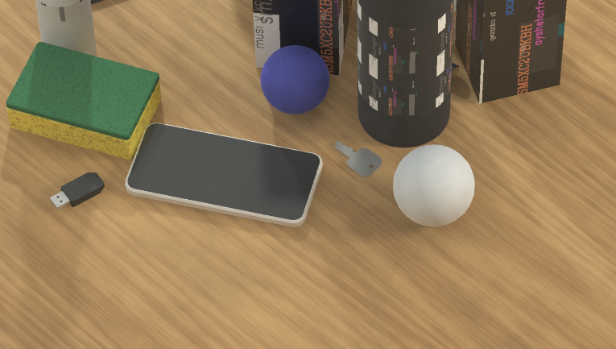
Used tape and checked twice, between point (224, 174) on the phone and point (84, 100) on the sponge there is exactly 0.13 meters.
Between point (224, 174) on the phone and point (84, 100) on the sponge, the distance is 0.13 meters.
